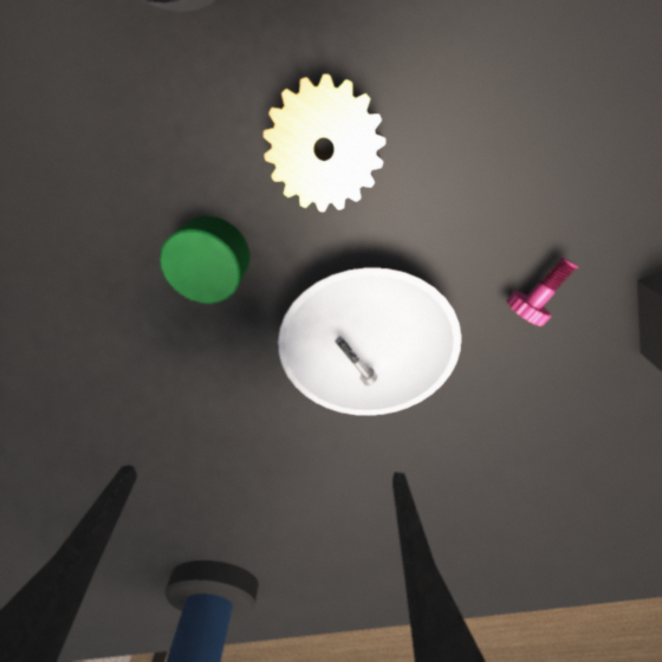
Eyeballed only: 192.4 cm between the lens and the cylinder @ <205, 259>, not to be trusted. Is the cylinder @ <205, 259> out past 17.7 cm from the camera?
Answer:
no
